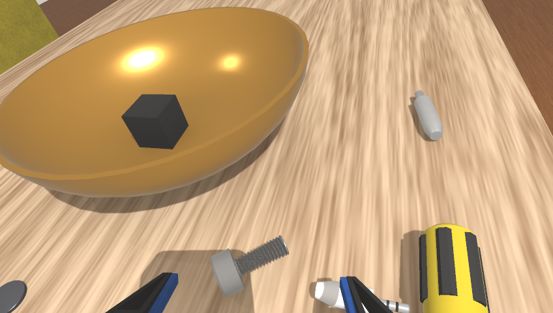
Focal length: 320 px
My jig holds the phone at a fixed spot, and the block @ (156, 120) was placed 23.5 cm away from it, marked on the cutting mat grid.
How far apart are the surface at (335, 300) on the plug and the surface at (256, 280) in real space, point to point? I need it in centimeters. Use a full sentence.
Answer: Between the surface at (335, 300) on the plug and the surface at (256, 280), the distance is 4.4 cm.
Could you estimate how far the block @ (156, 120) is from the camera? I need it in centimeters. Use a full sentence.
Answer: The block @ (156, 120) has a depth from the camera of 23.5 cm.
